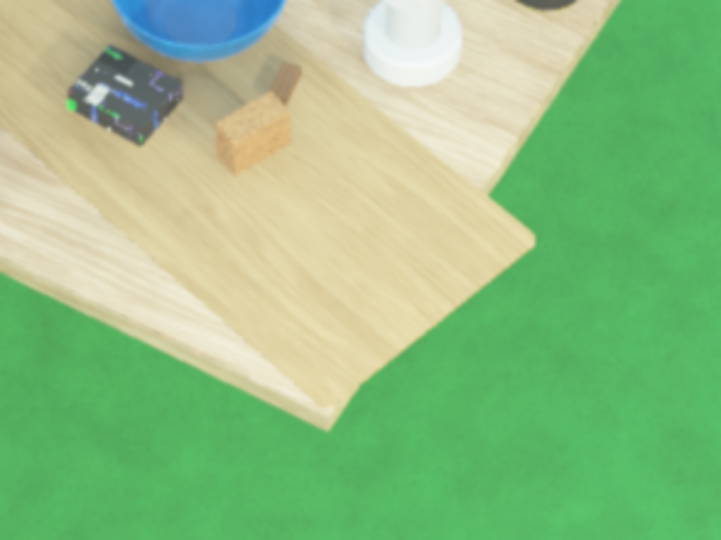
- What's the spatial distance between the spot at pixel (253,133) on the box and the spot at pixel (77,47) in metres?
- 0.24 meters
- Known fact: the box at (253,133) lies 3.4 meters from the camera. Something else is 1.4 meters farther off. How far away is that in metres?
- 4.8 meters
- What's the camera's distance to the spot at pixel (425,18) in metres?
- 3.46 meters
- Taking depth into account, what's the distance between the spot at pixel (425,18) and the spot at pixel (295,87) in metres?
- 0.16 meters
